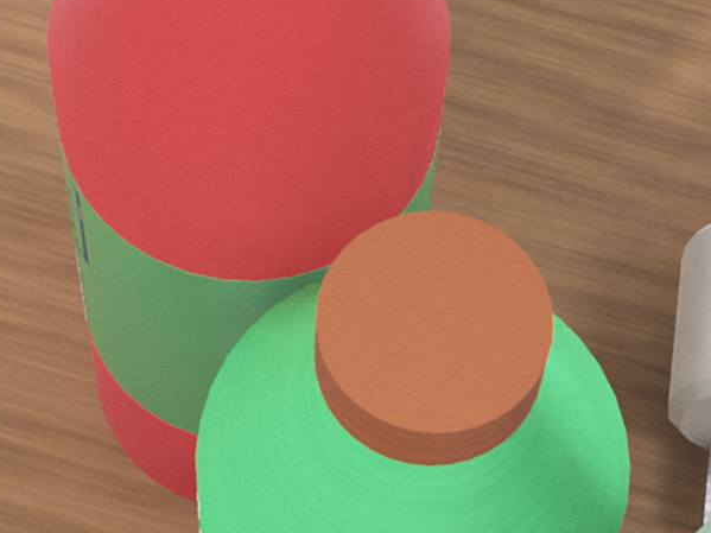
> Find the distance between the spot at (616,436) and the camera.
Around 0.411 meters
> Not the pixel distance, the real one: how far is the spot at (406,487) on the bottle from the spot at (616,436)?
Around 0.046 meters
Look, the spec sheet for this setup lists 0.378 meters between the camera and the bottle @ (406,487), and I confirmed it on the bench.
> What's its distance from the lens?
0.378 meters
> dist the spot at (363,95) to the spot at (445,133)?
Around 0.17 meters
